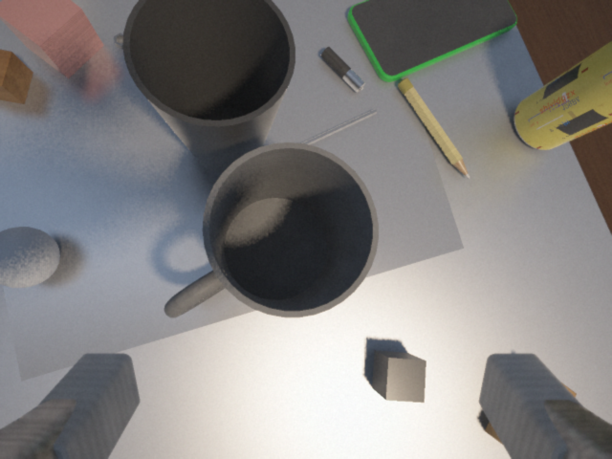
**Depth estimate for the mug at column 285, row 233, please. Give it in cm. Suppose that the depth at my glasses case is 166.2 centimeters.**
27.7 centimeters

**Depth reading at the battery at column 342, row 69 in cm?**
29.9 centimeters

